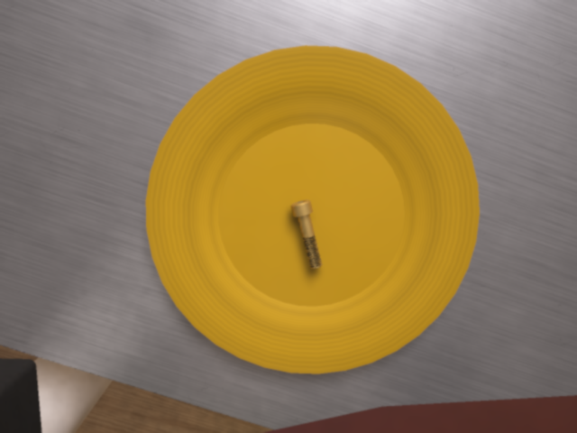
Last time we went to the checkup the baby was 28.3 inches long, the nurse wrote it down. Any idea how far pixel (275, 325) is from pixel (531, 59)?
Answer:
approx. 11 inches
